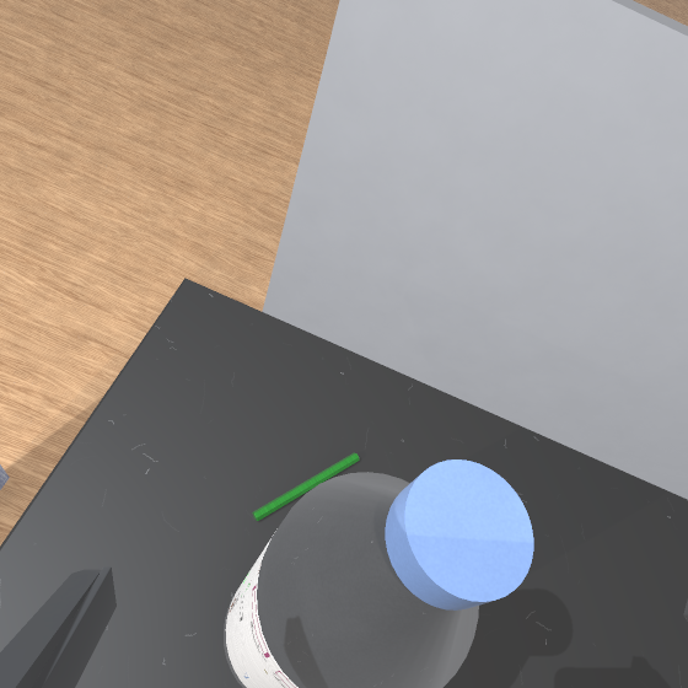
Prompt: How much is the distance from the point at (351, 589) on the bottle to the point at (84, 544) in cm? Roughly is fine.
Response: About 21 centimeters.

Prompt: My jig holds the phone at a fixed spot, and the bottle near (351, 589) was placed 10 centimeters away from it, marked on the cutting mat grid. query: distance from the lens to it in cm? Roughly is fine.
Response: Depth: 10 centimeters.

